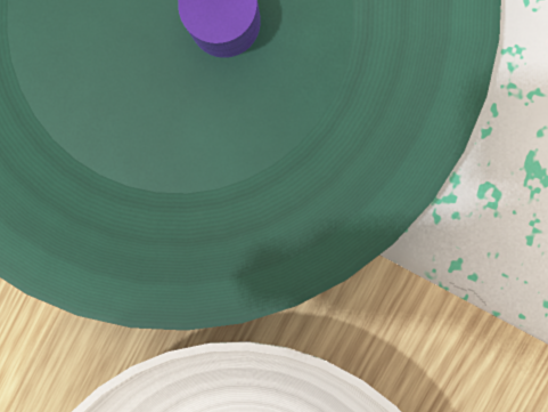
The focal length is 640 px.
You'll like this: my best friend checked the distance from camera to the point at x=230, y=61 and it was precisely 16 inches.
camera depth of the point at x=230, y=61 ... 16 inches
